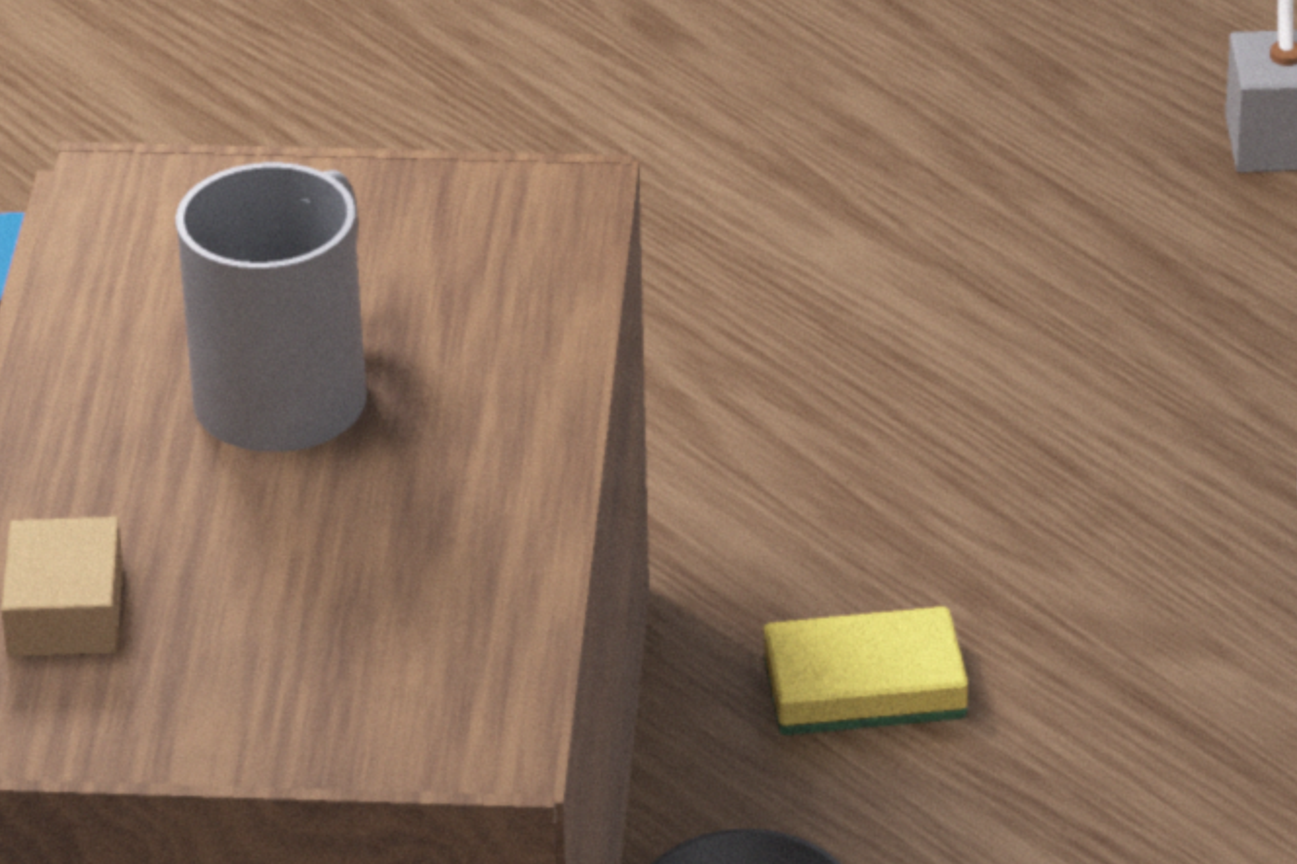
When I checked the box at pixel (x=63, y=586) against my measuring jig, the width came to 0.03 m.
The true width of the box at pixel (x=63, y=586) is 0.03 m.
